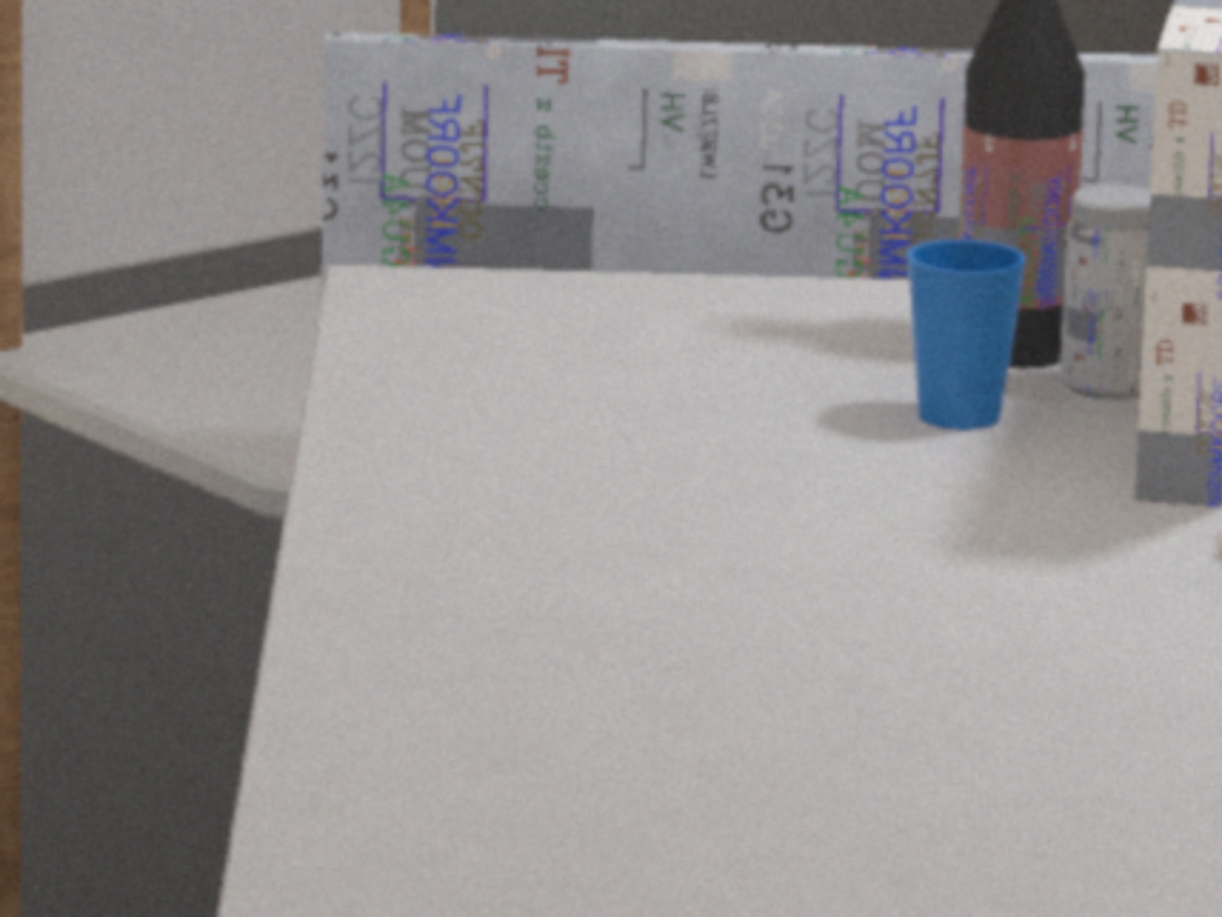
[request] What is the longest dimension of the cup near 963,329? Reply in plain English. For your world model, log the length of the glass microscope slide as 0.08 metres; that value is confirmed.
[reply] Roughly 0.12 metres at its longest.
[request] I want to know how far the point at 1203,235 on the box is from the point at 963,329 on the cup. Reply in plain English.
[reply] Approximately 0.21 metres.
